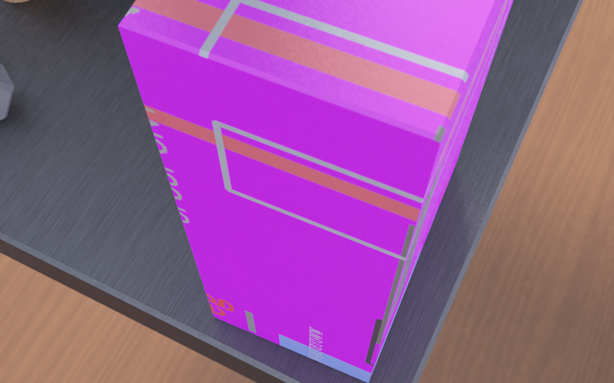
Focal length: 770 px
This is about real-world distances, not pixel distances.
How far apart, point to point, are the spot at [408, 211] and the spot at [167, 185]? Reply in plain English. Looks like 0.183 m.
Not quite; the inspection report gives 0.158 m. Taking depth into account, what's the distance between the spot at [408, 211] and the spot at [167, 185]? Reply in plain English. It's 0.158 m.
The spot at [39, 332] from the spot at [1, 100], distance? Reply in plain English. It comes to 0.852 m.
